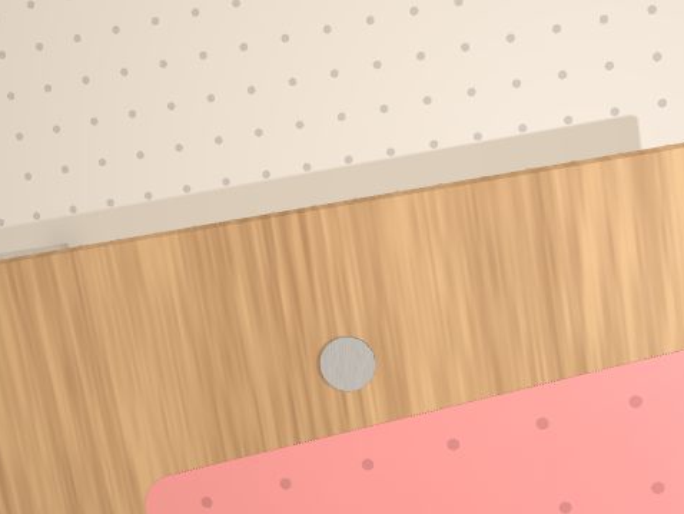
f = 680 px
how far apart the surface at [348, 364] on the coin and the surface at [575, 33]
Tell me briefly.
I'd say 76.3 cm.
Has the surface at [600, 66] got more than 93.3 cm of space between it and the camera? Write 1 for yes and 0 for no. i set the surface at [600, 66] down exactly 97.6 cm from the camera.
1
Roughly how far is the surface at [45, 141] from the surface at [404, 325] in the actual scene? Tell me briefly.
It comes to 92.4 cm.
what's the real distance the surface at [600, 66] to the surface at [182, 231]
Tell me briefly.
I get 82.9 cm.
